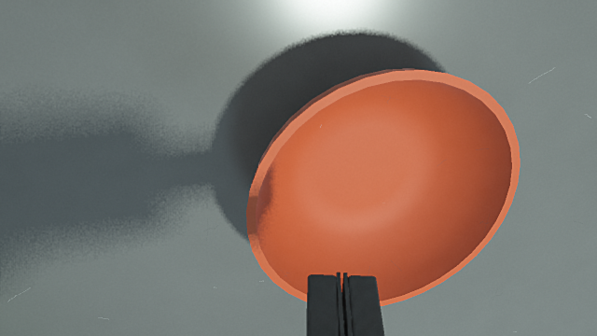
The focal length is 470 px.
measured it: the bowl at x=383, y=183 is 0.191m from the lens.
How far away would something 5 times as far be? 0.955m
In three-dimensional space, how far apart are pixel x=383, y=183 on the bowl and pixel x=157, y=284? 0.103m
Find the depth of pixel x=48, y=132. 0.157m
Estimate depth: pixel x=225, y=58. 0.156m
